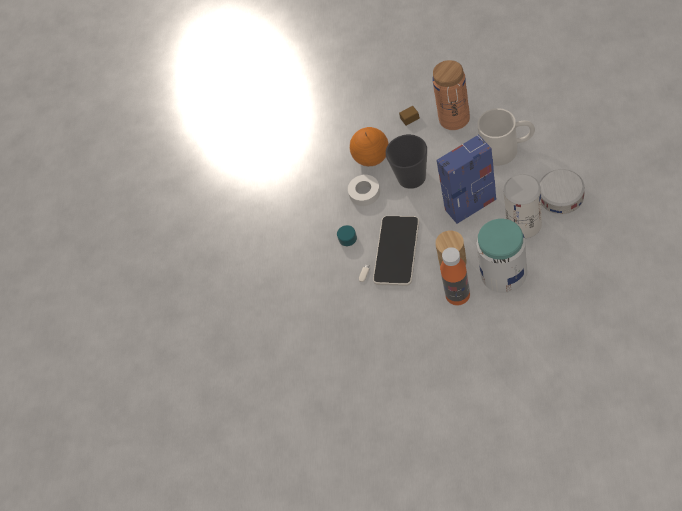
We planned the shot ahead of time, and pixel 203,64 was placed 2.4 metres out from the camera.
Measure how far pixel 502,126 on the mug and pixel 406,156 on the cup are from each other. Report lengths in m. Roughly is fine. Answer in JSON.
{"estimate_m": 0.2}
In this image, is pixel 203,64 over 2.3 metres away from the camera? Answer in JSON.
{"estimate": true}
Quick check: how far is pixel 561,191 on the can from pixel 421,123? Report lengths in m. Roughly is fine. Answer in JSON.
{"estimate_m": 0.4}
